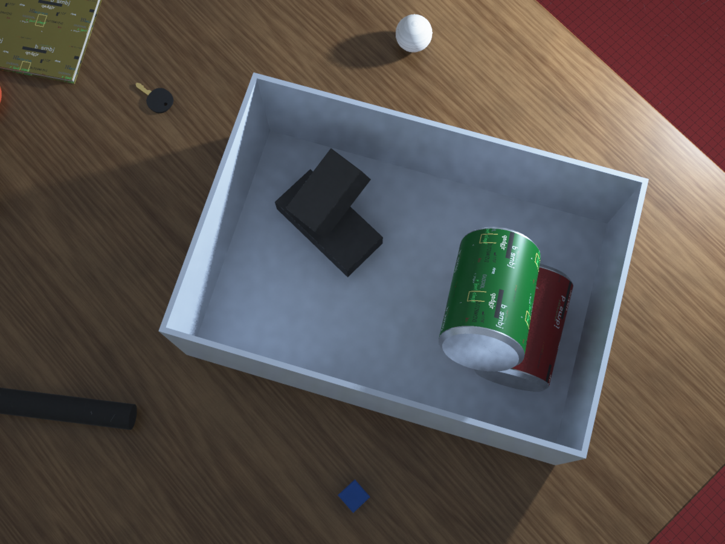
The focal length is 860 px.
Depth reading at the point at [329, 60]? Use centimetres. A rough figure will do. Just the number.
95
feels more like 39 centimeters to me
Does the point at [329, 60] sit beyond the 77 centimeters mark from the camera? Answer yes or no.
Yes
